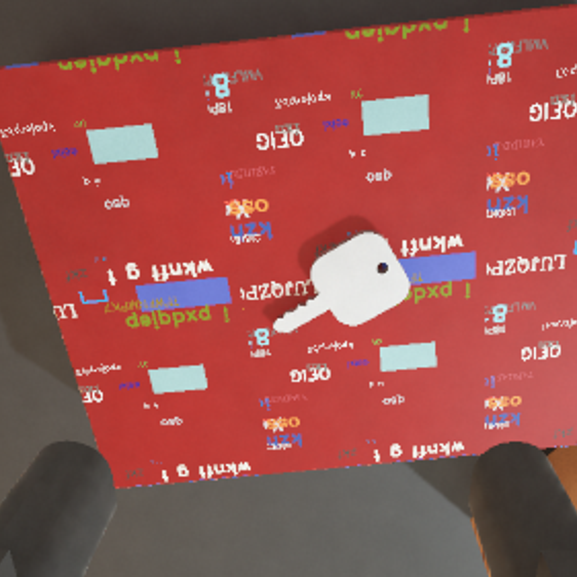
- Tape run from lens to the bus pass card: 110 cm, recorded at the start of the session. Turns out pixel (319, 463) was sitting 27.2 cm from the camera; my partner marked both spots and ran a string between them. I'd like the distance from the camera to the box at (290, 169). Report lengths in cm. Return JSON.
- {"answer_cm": 22.1}
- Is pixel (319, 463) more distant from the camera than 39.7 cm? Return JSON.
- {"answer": false}
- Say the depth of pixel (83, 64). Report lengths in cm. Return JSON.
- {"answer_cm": 21.1}
